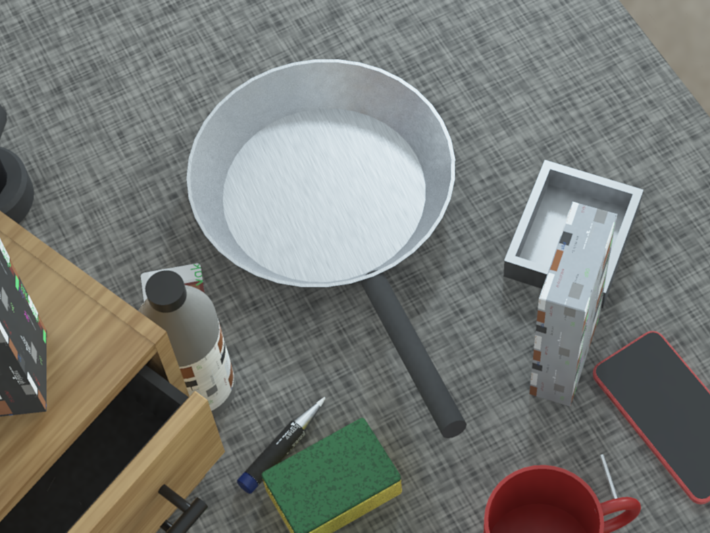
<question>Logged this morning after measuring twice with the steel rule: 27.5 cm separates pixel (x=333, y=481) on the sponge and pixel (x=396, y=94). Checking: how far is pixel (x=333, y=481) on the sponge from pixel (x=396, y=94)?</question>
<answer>27.5 cm.</answer>
